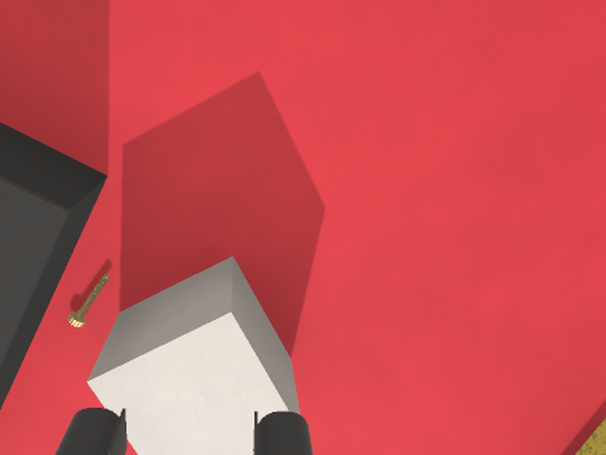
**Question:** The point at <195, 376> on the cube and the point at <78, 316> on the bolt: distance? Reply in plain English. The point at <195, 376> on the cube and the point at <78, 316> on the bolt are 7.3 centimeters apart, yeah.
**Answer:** I get 7.3 centimeters.

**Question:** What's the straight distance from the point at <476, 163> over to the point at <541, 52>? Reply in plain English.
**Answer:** Straight line: 4.6 centimeters.

